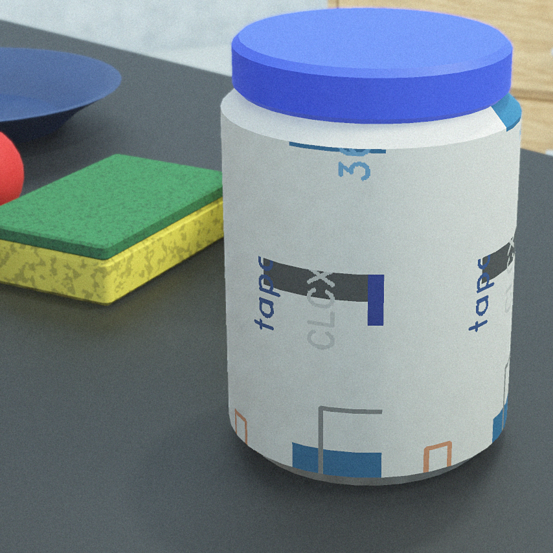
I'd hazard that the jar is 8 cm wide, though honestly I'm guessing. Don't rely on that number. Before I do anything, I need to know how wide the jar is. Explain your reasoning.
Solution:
Depth ≈ 43.2 cm
Endpoints: (224, 246), (515, 246)
Apparent span = 515 - 224 = 291 px
Focal length ≈ 1510 px
True span = depth × apparent span / focal length = 43.2 × 291 / 1510 = 8.3 cm
